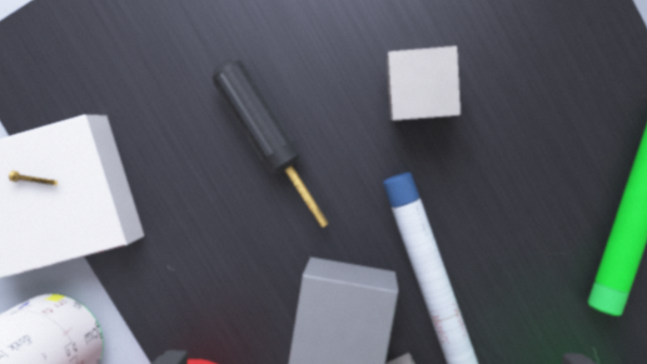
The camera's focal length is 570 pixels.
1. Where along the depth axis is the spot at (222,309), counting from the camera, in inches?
~12.1 in
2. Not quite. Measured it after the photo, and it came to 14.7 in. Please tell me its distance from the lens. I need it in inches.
14.7 in
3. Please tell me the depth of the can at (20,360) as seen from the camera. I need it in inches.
~11.9 in
